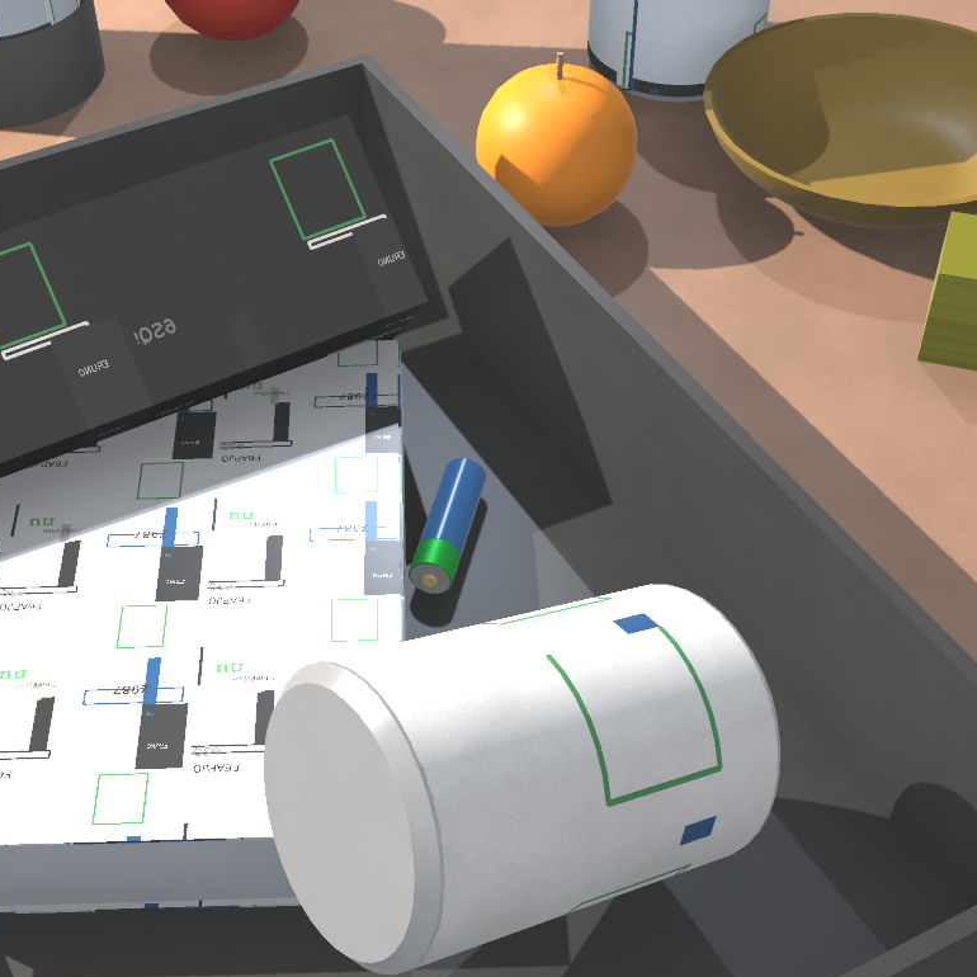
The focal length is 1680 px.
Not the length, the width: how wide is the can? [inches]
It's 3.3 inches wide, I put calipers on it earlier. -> It's 3.3 inches, as stated.
